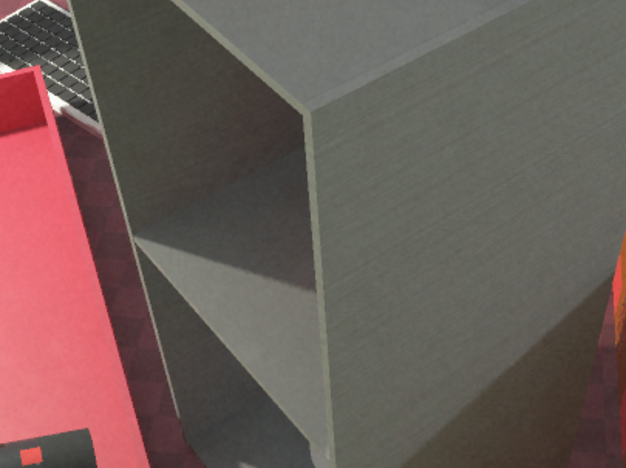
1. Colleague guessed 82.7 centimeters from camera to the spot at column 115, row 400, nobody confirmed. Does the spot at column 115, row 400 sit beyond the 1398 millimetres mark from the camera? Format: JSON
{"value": false}
